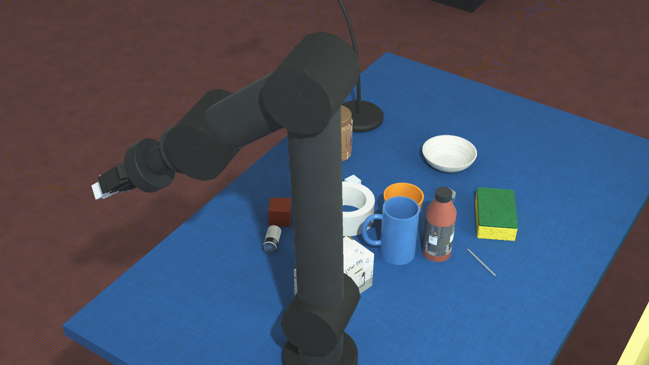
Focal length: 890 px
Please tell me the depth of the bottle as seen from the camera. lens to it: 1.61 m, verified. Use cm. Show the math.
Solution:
Distance = 161.0 cm (as stated)
No estimate is needed, so the answer is 161.0 cm.
